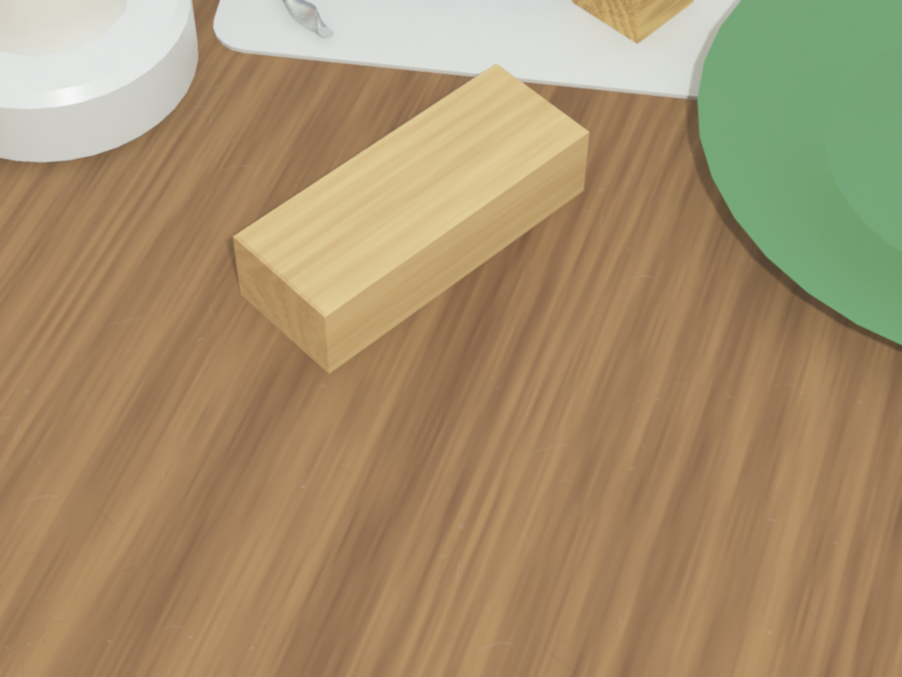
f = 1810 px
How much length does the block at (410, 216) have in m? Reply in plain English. The true length of the block at (410, 216), not its pixel size, is 0.125m.
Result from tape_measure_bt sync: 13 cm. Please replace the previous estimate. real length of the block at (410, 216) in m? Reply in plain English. The true length of the block at (410, 216), not its pixel size, is 0.13m.
